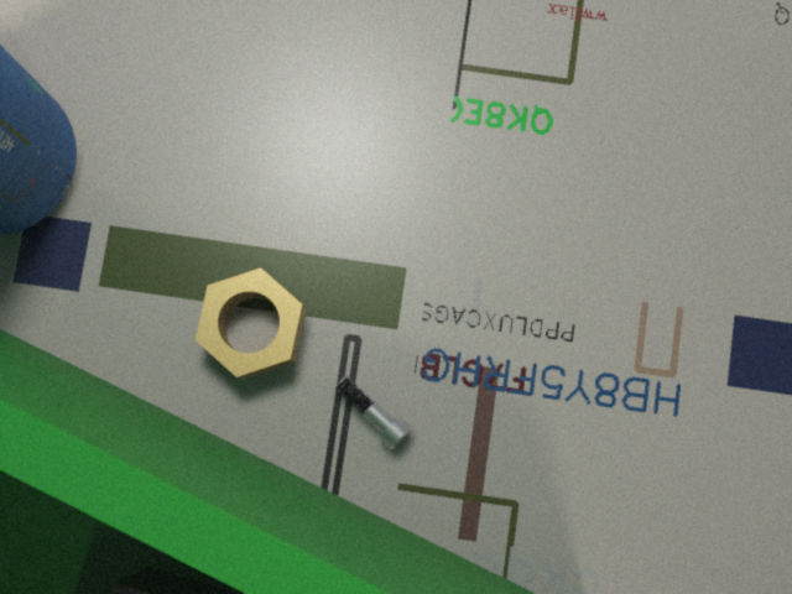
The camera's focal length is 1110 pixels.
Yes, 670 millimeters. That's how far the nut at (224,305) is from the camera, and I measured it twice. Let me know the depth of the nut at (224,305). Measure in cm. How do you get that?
Depth ≈ 67.0 cm (given)
There's nothing to calculate: the depth is 67.0 cm.
